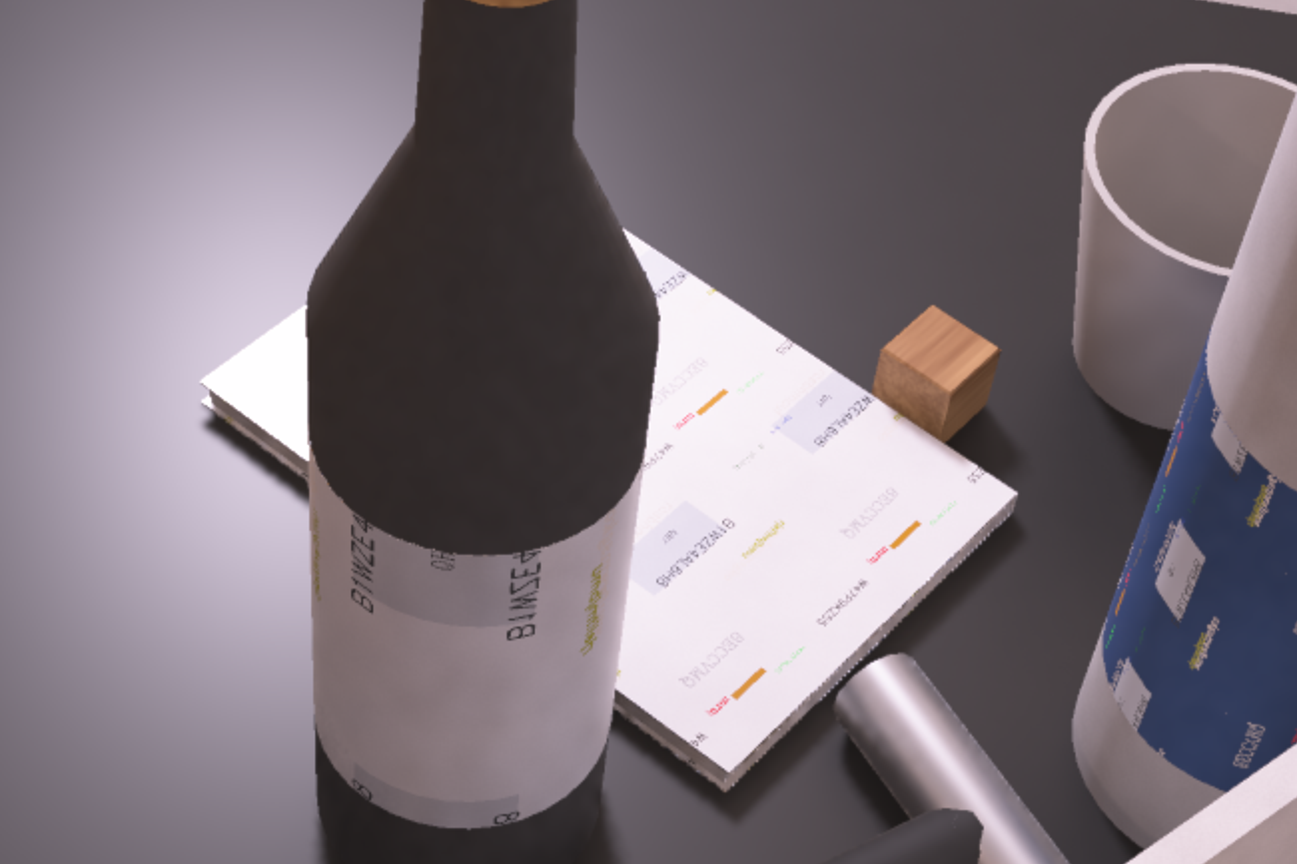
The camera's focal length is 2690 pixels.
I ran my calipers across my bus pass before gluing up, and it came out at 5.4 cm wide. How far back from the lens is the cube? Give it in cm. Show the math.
Actual span ≈ 3.6 cm
Edge pixels: (890, 341), (984, 404)
Span in pixels = √((984 − 890)² + (404 − 341)²) = 113 px
Depth = focal length × actual span ÷ span in pixels = 2690 × 3.6 ÷ 113 = 85.7 cm
